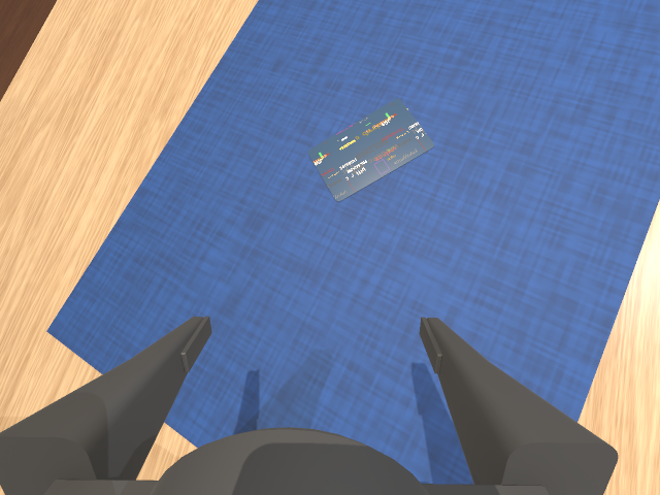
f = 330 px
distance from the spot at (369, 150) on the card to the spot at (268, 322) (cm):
15
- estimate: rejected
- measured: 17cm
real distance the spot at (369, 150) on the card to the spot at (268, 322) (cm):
17
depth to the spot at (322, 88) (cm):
32
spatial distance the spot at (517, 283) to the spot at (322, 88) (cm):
24
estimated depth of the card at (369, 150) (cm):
29
